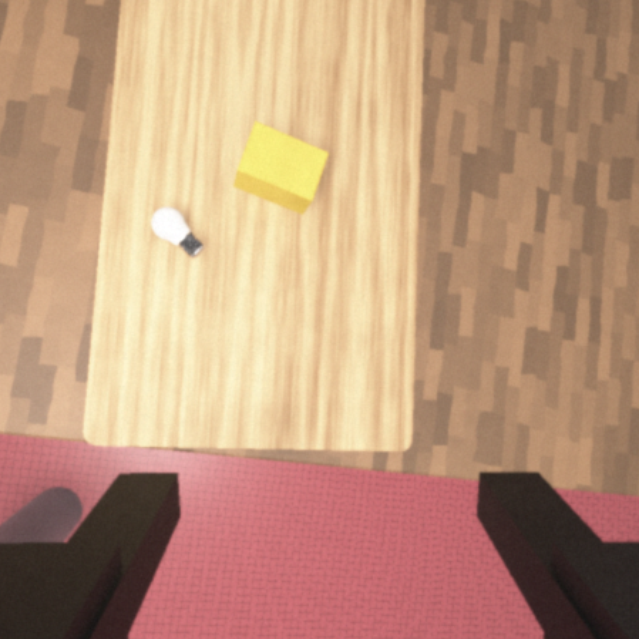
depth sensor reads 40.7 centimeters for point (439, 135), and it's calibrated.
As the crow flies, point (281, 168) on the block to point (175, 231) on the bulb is 7.9 centimeters.
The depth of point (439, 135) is 40.7 centimeters.
